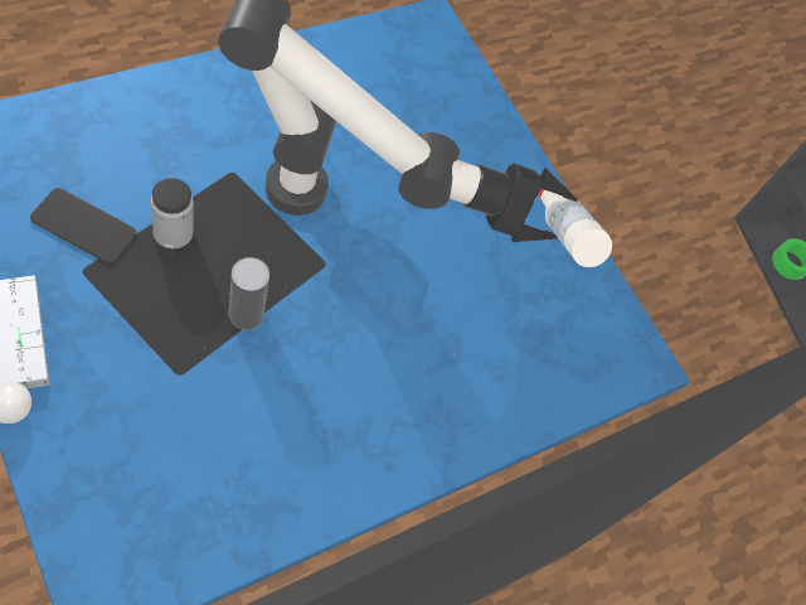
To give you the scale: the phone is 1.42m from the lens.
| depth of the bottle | 1.35m |
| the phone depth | 1.42m |
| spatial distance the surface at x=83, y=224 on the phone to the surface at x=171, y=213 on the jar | 0.16m |
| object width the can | 0.05m |
